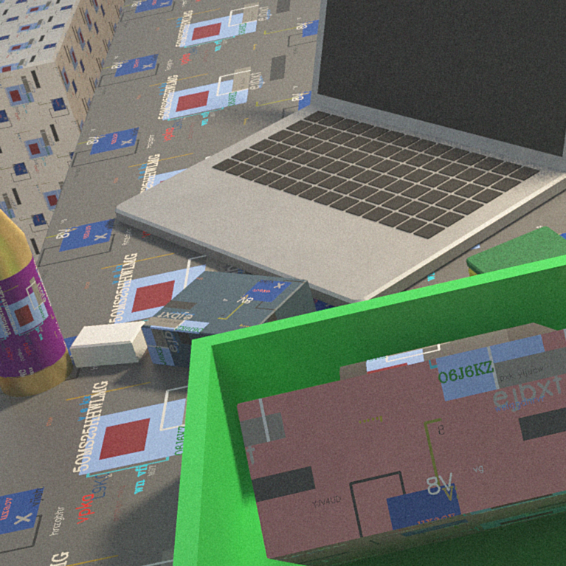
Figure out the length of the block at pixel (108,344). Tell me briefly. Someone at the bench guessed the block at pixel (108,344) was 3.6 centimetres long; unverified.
Maybe 5 centimetres.

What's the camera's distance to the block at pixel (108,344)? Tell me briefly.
111.8 centimetres or so.

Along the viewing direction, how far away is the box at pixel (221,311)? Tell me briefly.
Roughly 110.1 centimetres.

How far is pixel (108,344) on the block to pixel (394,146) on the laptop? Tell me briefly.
30.4 centimetres

